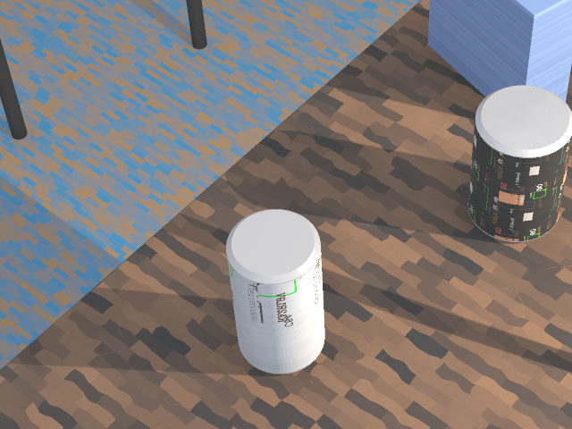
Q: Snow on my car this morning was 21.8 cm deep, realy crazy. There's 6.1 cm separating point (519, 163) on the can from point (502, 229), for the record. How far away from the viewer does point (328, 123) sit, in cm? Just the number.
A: 89.4
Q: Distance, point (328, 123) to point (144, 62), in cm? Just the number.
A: 106.3
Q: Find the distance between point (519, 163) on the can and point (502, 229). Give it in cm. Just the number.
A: 6.1
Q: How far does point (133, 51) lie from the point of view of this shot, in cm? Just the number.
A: 193.6
